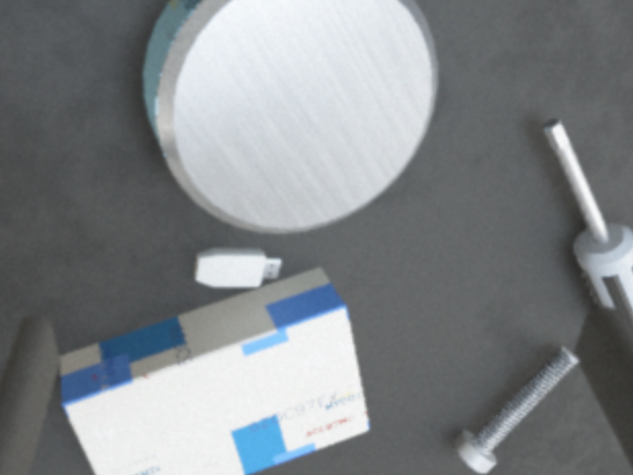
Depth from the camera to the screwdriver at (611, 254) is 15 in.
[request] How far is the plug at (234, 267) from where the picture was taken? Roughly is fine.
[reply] 13 in
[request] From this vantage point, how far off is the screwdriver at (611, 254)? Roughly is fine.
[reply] 15 in
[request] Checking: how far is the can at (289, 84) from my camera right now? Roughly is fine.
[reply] 10 in
